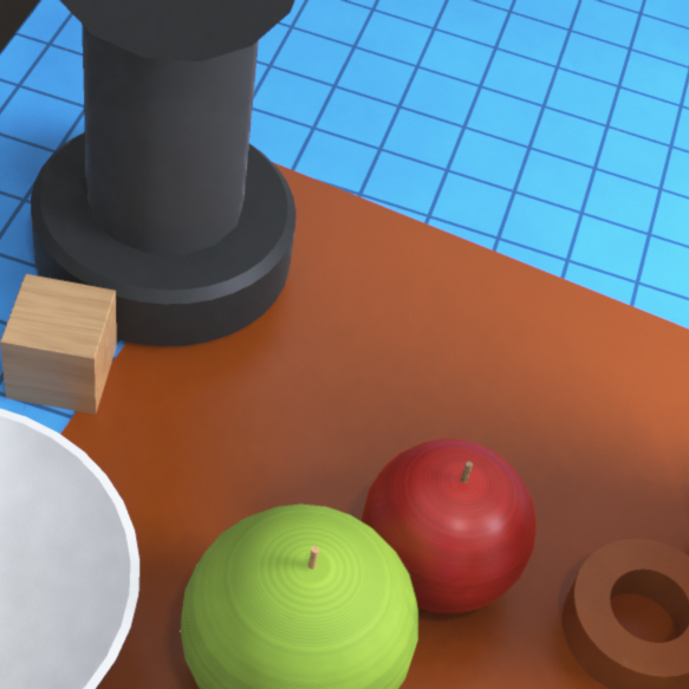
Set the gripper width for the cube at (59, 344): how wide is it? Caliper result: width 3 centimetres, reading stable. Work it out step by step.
Physical size = 3.0 cm, as given
There's nothing to calculate: the width is 3.0 cm.
